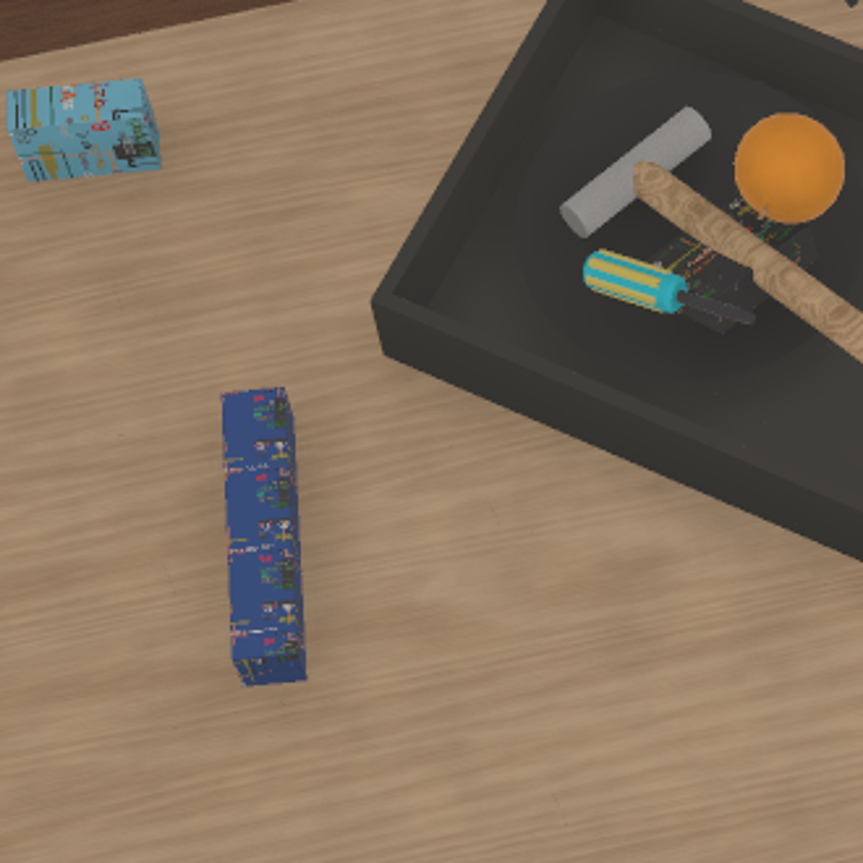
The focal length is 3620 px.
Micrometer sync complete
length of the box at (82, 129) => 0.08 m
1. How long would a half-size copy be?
0.04 m.
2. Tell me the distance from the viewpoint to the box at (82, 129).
2.02 m.
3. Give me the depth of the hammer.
1.98 m.
